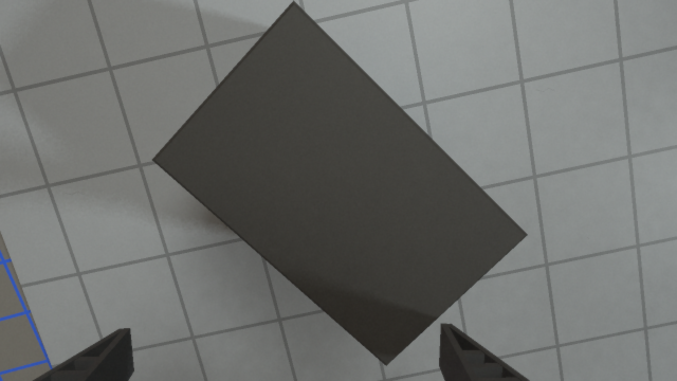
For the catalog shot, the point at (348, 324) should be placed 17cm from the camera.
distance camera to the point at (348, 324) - 13.1cm
